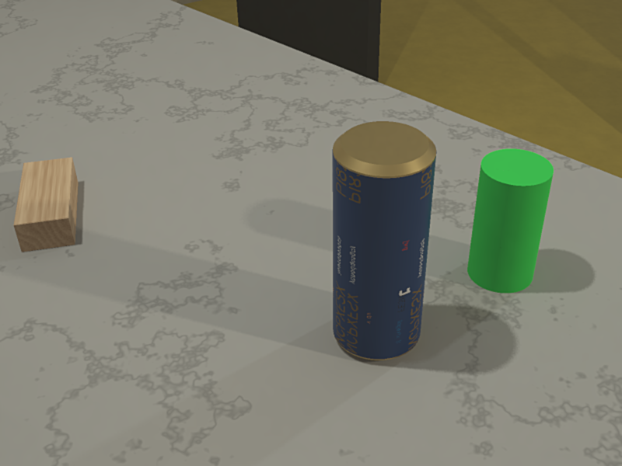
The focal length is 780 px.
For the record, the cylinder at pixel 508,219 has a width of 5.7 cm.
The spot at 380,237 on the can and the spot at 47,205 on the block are 37 cm apart.
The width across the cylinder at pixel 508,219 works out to 5.7 cm.
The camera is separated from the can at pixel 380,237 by 54.9 cm.
